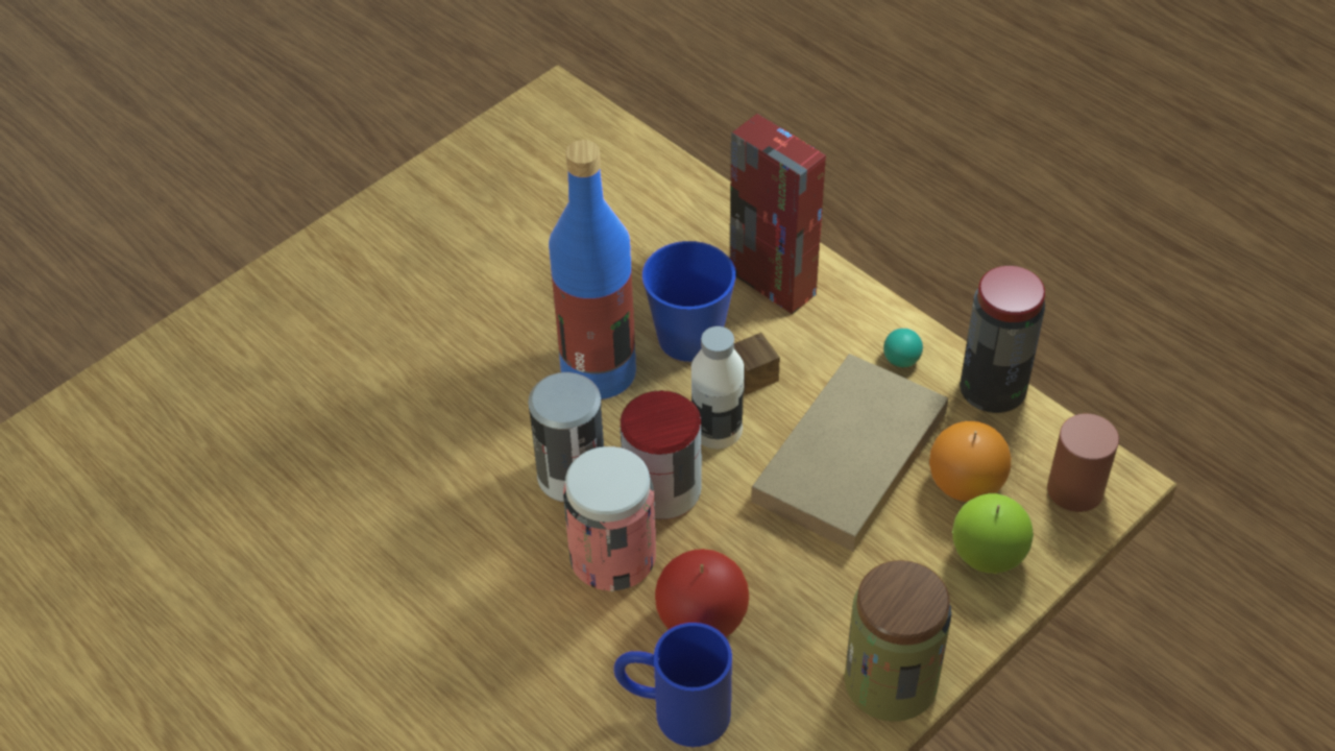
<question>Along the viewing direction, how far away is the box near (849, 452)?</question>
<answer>172cm</answer>
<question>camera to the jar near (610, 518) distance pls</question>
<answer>157cm</answer>
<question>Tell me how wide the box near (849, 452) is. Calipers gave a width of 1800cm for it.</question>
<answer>It looks closer to 12cm, so I'd double-check that 1800cm.</answer>
